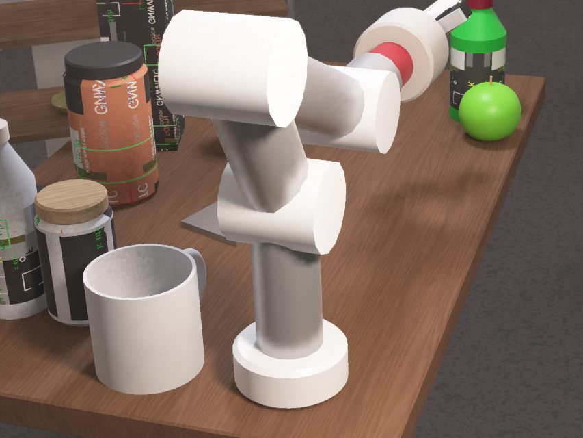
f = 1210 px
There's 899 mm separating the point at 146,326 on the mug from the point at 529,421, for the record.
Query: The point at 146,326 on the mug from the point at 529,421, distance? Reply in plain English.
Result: Using the given value, 899 mm.
